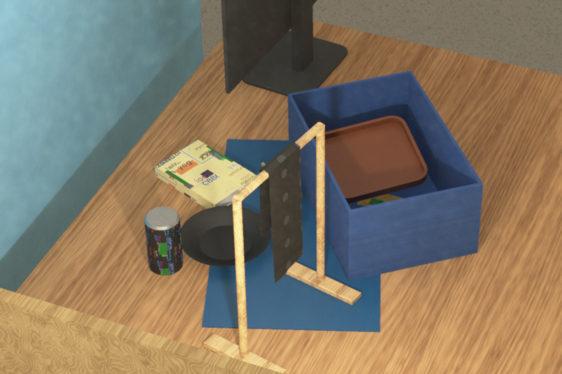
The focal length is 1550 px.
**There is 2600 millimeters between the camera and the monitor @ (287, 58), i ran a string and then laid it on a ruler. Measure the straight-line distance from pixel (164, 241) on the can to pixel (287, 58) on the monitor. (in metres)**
around 0.56 meters

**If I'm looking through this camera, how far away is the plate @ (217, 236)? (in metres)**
around 2.26 meters

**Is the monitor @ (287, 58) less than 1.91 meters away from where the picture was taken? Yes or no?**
no

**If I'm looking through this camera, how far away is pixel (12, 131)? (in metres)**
around 2.27 meters

